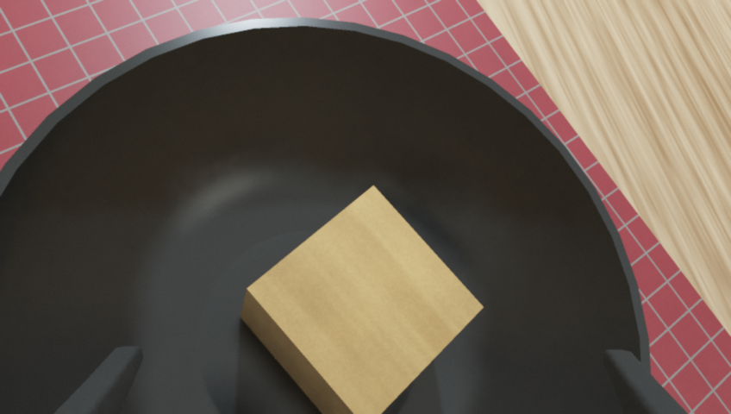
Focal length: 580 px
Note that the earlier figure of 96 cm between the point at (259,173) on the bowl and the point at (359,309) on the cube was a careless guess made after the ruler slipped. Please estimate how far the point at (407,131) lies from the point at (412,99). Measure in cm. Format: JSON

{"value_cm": 1.1}

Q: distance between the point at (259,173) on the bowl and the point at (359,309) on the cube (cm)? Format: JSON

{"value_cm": 6.8}

